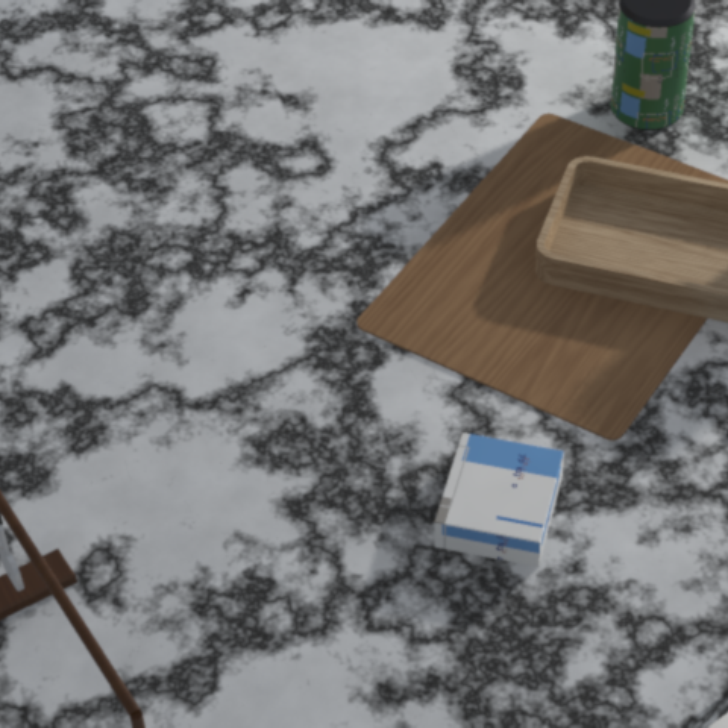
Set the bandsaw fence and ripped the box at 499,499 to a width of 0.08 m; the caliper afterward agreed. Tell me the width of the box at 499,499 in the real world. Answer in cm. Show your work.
Real size ≈ 8.0 cm (as stated)
So the width is 8.0 cm.
